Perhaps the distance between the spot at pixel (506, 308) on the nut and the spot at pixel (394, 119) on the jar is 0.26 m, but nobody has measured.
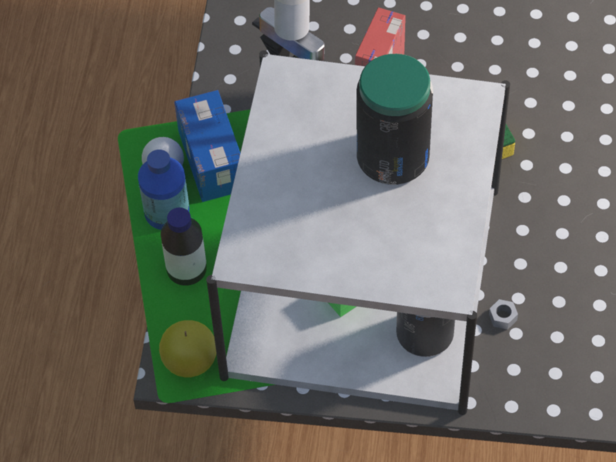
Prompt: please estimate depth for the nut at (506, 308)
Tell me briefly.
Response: The depth of the nut at (506, 308) is 2.43 m.

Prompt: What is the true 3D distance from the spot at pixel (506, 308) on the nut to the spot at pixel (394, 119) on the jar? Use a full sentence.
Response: Between the spot at pixel (506, 308) on the nut and the spot at pixel (394, 119) on the jar, the distance is 0.4 m.

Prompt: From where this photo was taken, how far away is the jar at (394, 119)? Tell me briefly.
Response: The scene depth at the jar at (394, 119) is 2.14 m.

